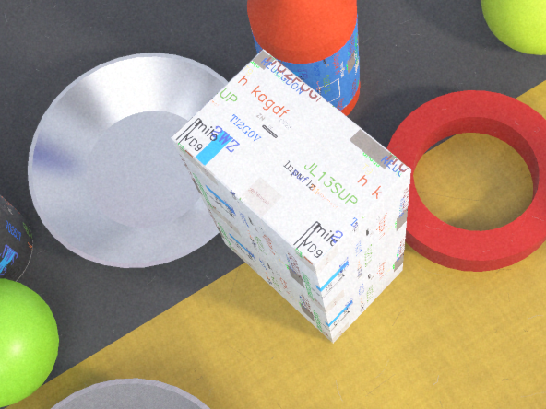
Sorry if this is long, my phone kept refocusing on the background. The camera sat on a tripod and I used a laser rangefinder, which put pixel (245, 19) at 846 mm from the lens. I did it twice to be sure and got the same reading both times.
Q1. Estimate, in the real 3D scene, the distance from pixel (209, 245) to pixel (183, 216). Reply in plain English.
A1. Straight line: 34 mm.

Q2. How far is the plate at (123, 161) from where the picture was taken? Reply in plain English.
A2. 803 mm.

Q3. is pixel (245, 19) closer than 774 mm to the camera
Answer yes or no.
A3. no

